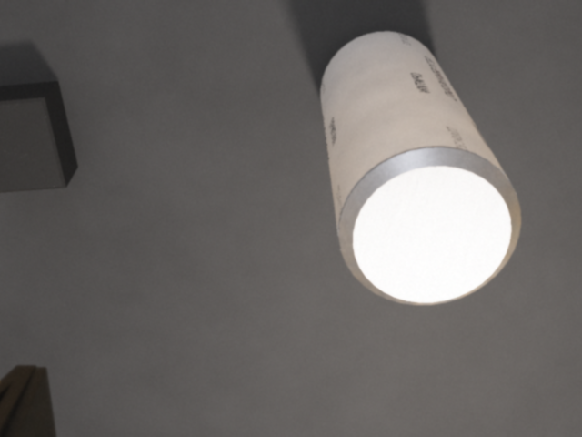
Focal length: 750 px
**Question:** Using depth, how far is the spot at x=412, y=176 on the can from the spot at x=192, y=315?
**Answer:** 0.214 m

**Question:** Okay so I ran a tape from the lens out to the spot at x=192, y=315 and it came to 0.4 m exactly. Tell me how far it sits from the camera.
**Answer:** 0.4 m

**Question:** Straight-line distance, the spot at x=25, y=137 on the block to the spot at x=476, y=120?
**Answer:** 0.202 m

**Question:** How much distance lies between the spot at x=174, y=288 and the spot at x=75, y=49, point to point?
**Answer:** 0.131 m

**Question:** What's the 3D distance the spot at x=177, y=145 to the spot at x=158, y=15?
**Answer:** 0.061 m

